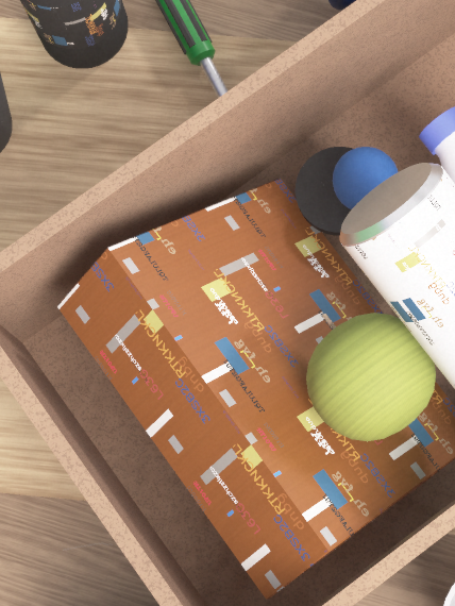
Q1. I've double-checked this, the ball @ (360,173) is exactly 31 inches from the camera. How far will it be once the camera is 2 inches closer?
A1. 29 inches

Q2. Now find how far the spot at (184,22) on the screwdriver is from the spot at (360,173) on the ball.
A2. 6.3 inches

